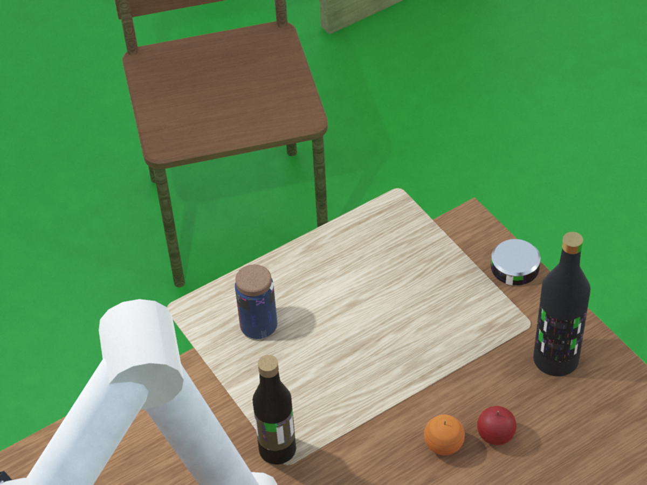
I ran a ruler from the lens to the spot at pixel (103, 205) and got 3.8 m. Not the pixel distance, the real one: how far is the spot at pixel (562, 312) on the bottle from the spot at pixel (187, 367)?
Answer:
0.63 m.
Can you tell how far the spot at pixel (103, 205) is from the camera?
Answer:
3.8 m.
